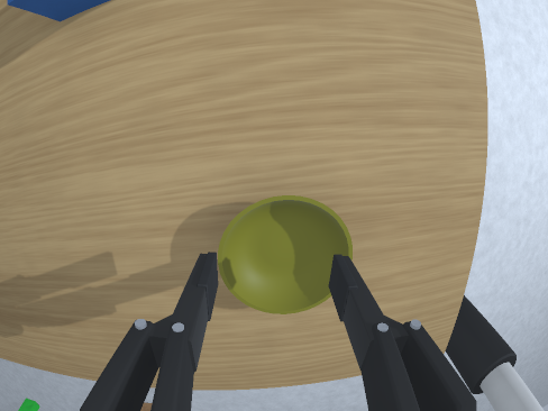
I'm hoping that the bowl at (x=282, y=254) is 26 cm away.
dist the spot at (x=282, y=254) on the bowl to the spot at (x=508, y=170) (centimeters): 145
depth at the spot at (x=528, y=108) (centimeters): 99
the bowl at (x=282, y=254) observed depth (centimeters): 22
